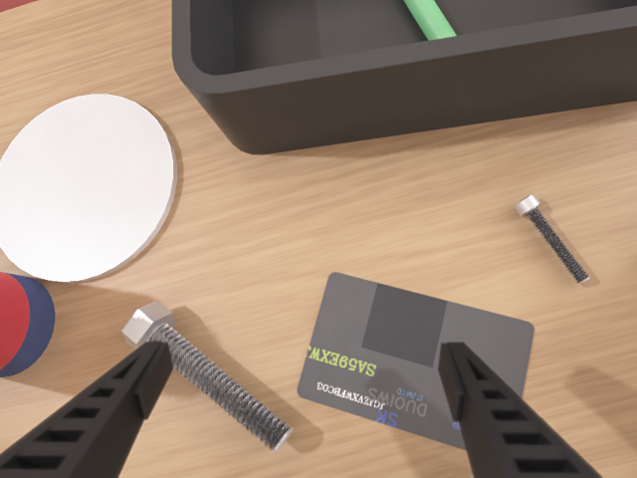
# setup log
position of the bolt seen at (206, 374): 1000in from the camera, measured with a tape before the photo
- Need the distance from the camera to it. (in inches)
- It looks closer to 7in, so I'd double-check that 1000in.
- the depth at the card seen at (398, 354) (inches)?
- 7in.
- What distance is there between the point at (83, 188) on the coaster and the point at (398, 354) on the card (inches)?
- 6.6in.
